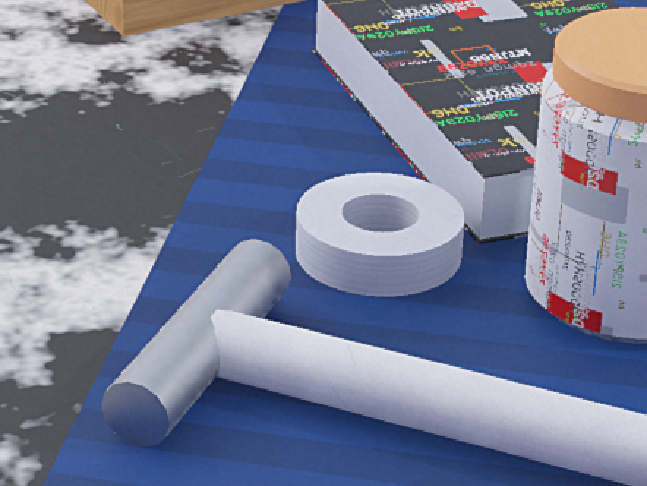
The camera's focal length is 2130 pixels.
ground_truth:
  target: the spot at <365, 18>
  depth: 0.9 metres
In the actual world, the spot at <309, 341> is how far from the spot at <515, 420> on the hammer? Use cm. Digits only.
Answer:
7.3
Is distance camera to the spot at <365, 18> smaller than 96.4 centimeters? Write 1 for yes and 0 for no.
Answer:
1
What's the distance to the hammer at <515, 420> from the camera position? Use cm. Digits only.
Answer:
66.8
